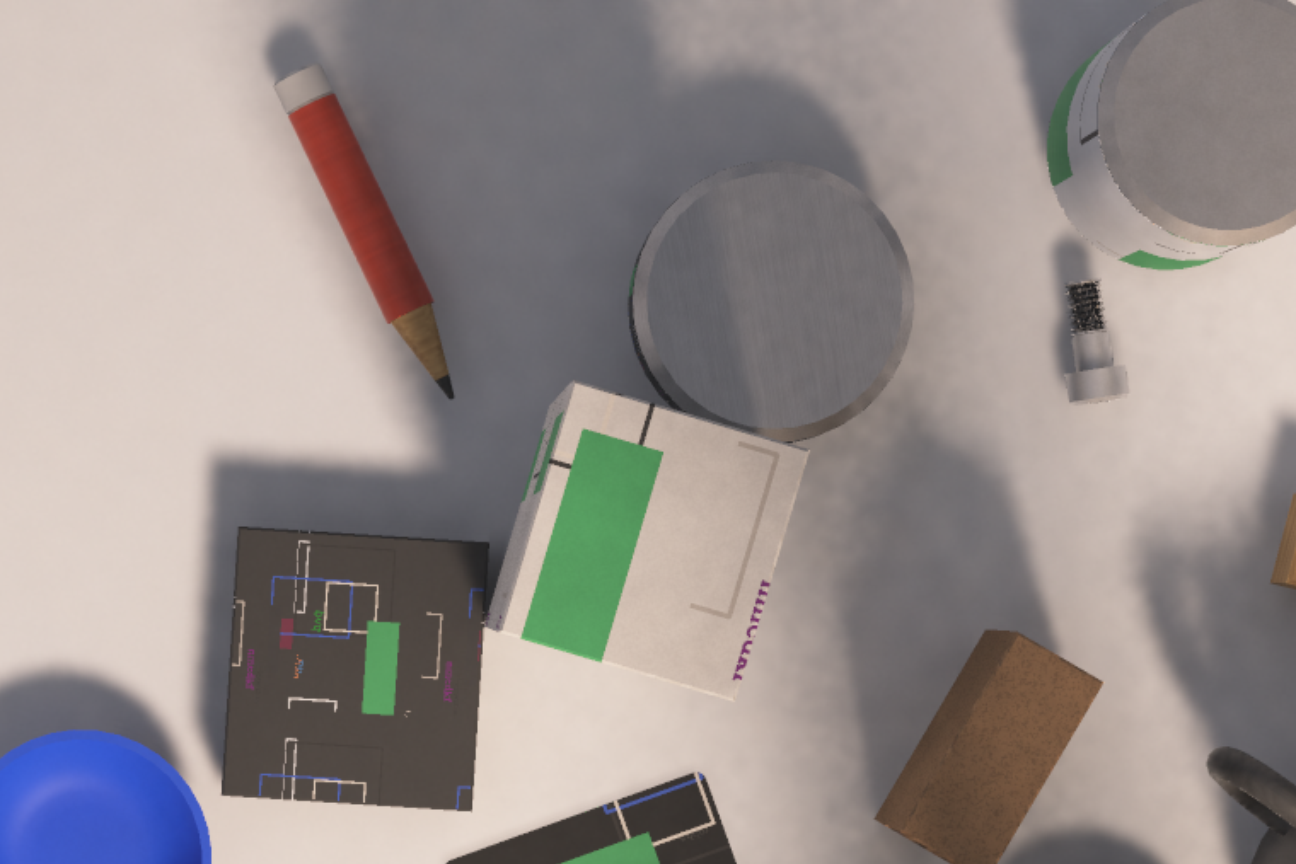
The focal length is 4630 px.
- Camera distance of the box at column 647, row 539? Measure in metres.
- 1.25 metres
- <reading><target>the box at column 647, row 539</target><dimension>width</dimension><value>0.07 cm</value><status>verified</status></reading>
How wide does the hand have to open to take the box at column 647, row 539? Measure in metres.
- Roughly 0.07 metres. The 0.07 cm figure must have the wrong number or unit.
